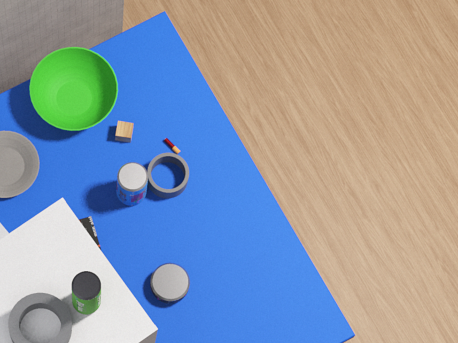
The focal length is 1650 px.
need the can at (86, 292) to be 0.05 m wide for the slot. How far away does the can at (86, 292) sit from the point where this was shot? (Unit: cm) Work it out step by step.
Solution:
Physical size ≈ 5.1 cm
Opposite edges: (71, 292), (100, 292)
Size in the image = 100 − 71 = 29 px
Depth = focal length × physical size / size in the image = 1650 × 5.1 / 29 = 290.2 cm
